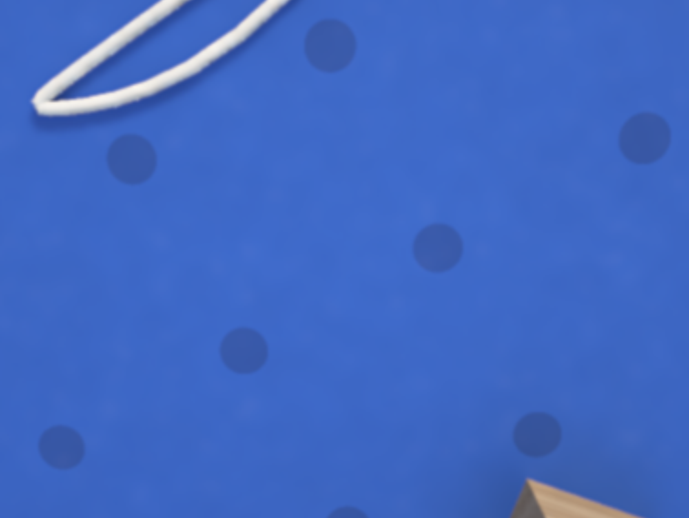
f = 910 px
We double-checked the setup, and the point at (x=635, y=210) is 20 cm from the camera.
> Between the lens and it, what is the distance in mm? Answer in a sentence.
The distance between the lens and the point at (x=635, y=210) is 200 mm.
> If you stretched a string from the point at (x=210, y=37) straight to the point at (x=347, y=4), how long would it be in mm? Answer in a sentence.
The direct distance between the point at (x=210, y=37) and the point at (x=347, y=4) works out to 30 mm.
